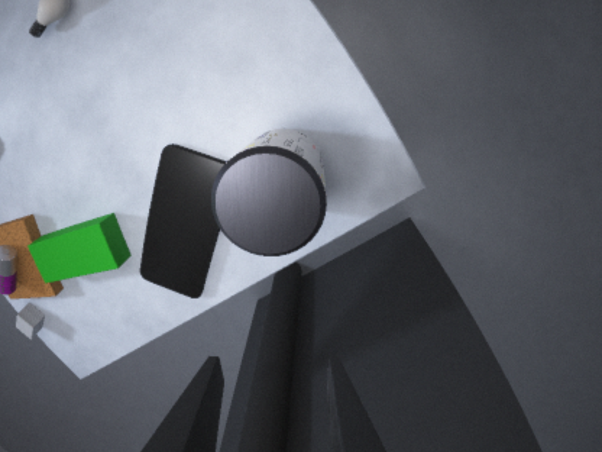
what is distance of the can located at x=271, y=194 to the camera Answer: about 207 millimetres
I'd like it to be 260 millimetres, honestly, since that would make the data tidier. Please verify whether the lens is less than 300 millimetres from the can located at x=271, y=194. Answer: yes
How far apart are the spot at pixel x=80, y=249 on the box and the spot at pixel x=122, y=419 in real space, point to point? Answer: about 1915 millimetres
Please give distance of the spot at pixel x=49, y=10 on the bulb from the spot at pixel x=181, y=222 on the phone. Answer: about 265 millimetres
